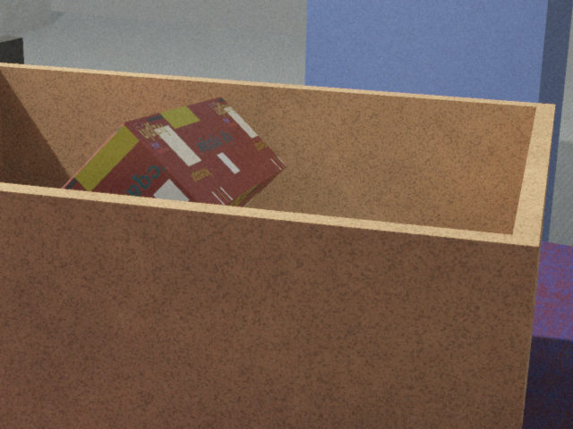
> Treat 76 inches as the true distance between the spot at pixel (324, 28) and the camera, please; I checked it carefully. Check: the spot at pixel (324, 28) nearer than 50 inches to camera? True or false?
false
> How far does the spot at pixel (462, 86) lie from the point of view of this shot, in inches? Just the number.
73
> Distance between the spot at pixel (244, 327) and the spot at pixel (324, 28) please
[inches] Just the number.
62
